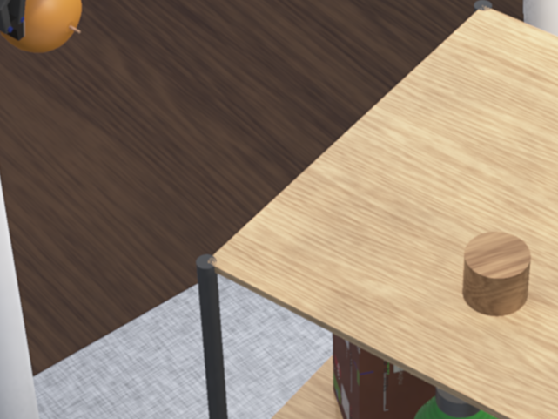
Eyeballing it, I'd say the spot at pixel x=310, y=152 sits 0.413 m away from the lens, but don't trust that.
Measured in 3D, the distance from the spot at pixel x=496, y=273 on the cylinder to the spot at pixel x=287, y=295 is 0.125 m.
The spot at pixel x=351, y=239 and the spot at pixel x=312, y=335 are 0.486 m apart.
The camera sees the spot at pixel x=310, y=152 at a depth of 2.793 m.
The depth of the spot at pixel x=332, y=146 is 1.251 m.
